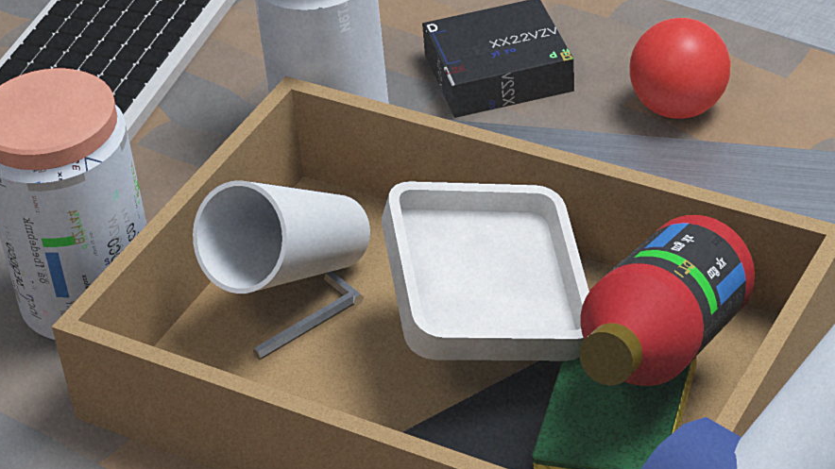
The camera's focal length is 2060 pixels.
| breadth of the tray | 11.2cm. |
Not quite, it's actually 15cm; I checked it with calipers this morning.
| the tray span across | 15cm. |
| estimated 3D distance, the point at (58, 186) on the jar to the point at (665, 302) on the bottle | 47.8cm. |
